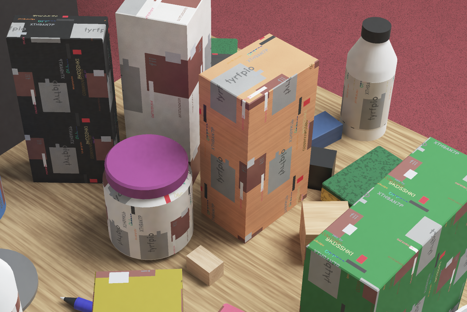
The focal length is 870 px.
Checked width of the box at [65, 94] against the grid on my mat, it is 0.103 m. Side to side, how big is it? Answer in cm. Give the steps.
True size = 10.3 cm (from the question)
Answer: 10.3 cm
